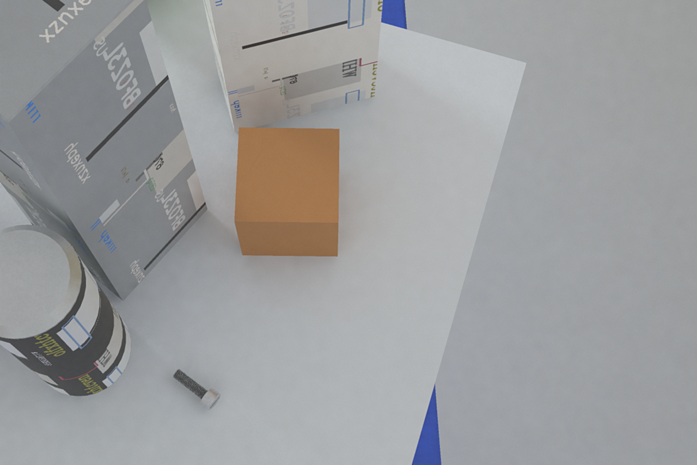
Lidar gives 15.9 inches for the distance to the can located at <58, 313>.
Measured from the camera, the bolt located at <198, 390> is 19.9 inches away.
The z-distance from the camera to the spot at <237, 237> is 21.3 inches.
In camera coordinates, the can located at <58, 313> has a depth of 15.9 inches.
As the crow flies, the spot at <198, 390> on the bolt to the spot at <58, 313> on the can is 4.6 inches.
